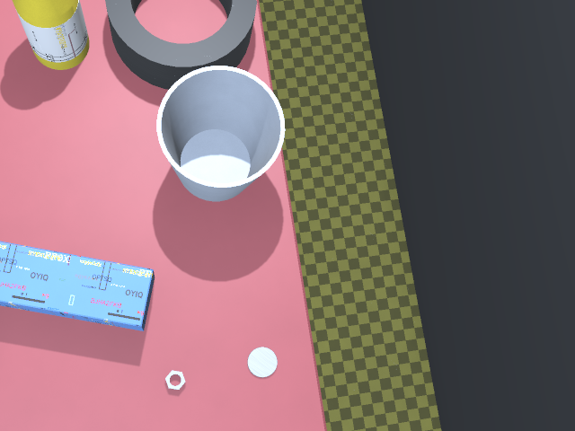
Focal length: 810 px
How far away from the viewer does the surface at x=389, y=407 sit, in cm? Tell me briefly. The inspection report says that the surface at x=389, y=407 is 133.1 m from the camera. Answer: Roughly 133.1 cm. The 133.1 m figure must have the wrong number or unit.
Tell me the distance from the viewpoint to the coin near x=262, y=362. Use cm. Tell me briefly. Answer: Around 60.1 cm.
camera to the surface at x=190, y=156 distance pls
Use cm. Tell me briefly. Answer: I'd say 62.6 cm.
